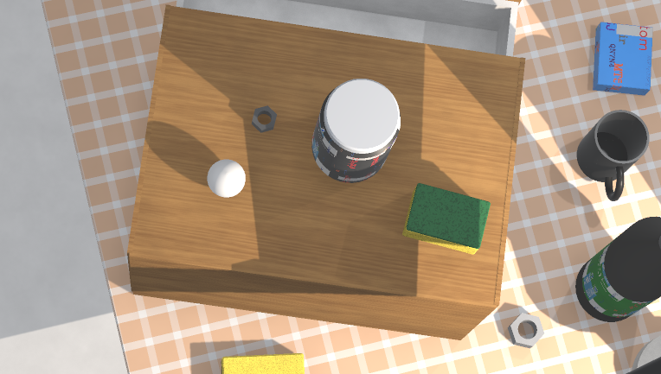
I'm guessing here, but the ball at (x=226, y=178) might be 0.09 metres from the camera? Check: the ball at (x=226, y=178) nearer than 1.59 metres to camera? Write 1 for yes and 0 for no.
0

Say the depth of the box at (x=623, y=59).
About 2.35 metres

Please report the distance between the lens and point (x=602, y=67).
About 2.35 metres

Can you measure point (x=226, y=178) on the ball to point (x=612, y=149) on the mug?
About 0.6 metres

